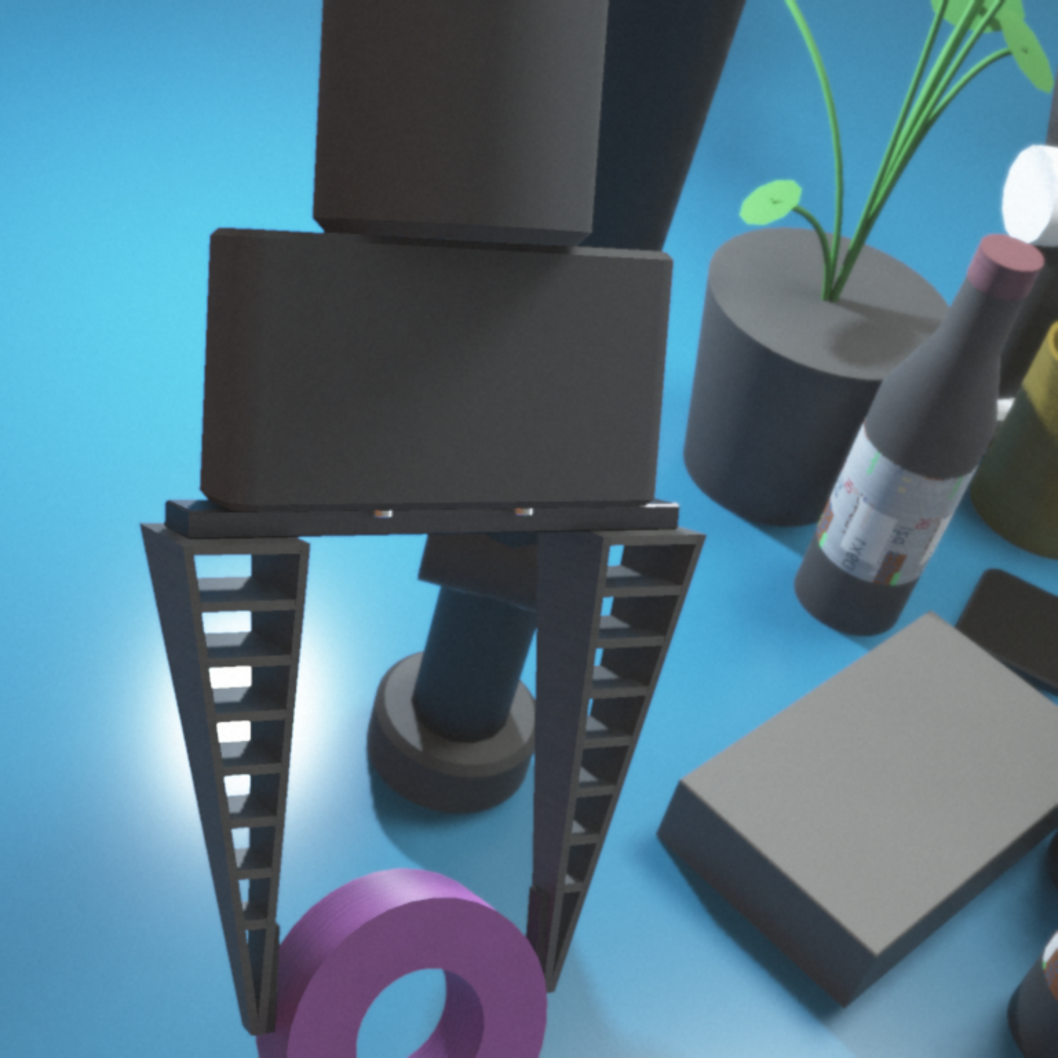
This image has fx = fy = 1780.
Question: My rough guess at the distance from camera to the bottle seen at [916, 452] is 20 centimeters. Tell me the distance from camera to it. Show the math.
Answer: Physical size ≈ 5.8 cm
Endpoints: (871, 406), (978, 460)
Apparent size = √((978 - 871)² + (460 - 406)²) = 120 px
Depth = focal length × physical size / apparent size = 1780 × 5.8 / 120 = 86.0 cm
